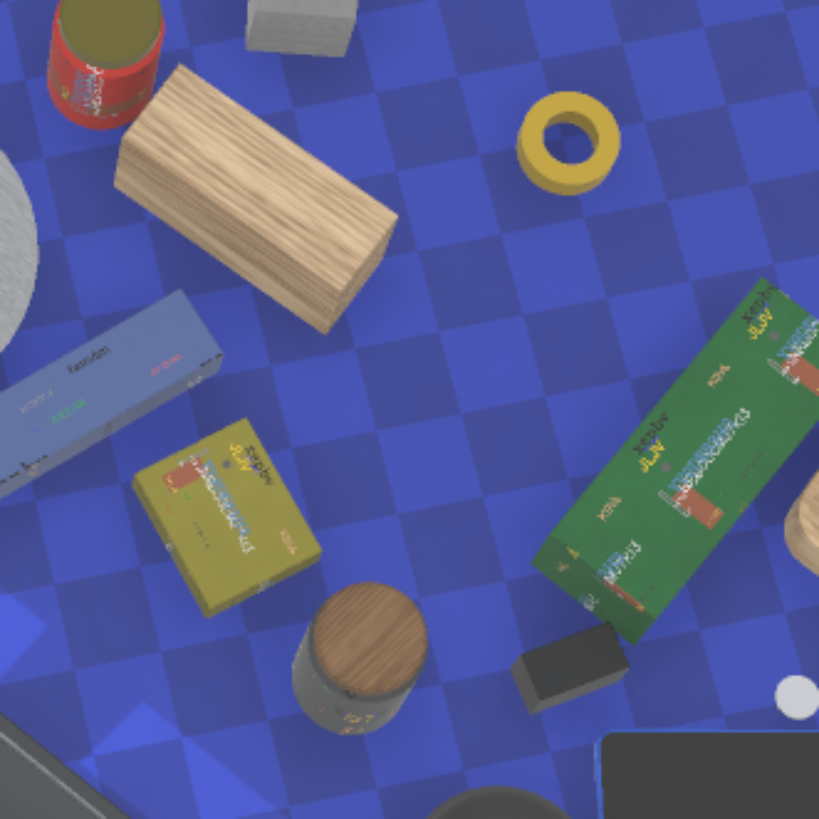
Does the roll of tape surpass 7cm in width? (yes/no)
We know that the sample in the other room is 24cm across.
No.

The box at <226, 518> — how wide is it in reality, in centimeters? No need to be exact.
About 7cm.

